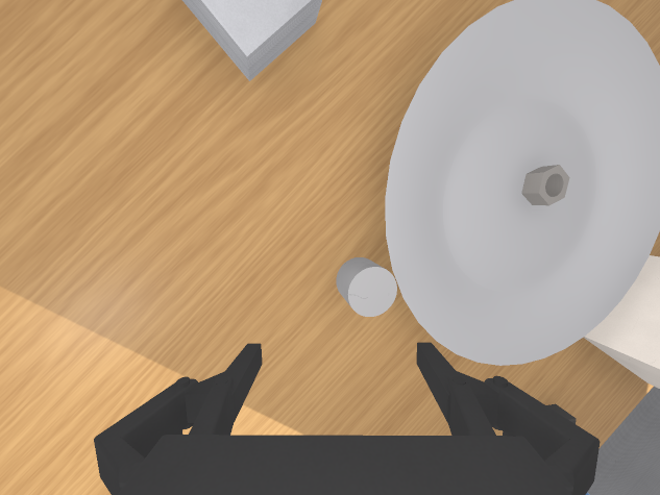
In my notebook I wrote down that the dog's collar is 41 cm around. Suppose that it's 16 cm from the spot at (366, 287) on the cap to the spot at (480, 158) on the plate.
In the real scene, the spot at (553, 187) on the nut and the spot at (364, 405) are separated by 28 cm, point to point.
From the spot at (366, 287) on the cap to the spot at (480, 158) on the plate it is 16 cm.
